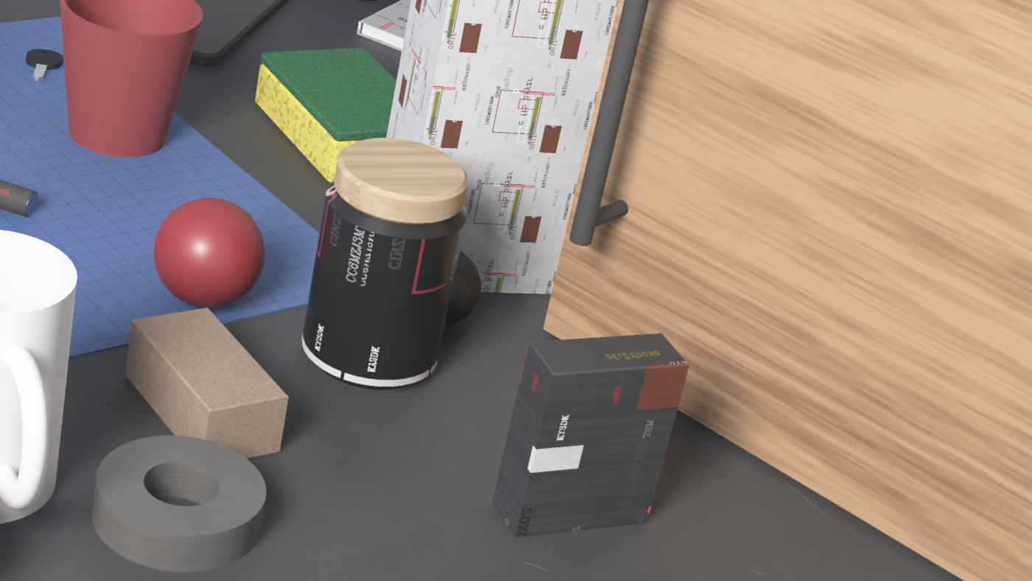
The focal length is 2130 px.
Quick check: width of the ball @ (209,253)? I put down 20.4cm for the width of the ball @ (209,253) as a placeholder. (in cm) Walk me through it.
Distance from the camera ≈ 103.5 cm
Endpoints: (170, 292), (248, 213)
Size in pixels = √((248 − 170)² + (292 − 213)²) = 111 px
True size = distance from the camera × size in pixels ÷ focal length = 103.5 × 111 ÷ 2130 = 5.4 cm
